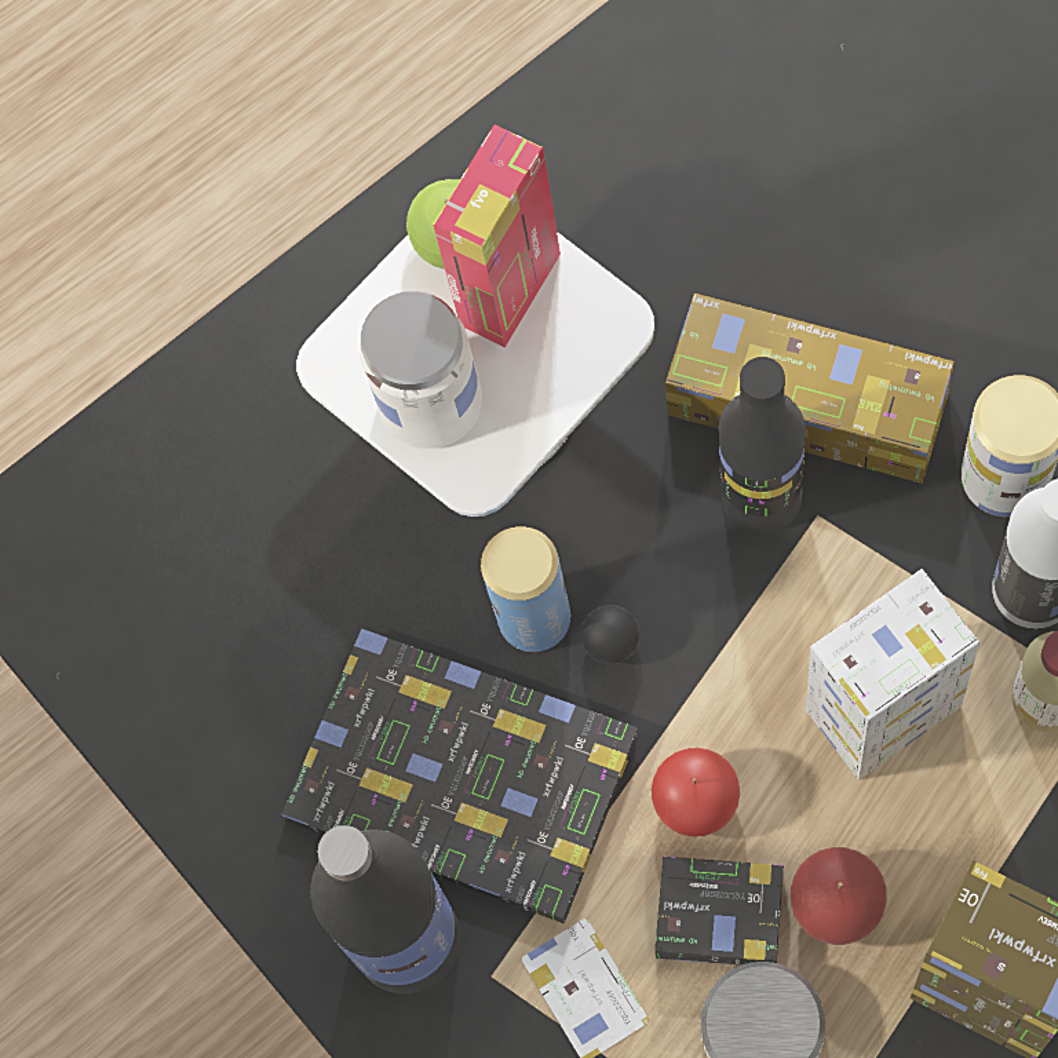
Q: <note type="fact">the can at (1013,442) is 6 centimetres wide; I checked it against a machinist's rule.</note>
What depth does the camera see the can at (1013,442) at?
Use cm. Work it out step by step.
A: Physical size ≈ 6.0 cm (given)
Edges: (970, 432), (1056, 459)
Apparent size = √((1056 − 970)² + (459 − 432)²) = 90 px
Focal length ≈ 2620 px
Distance = focal length × physical size ÷ apparent size = 2620 × 6.0 ÷ 90 = 174.7 cm
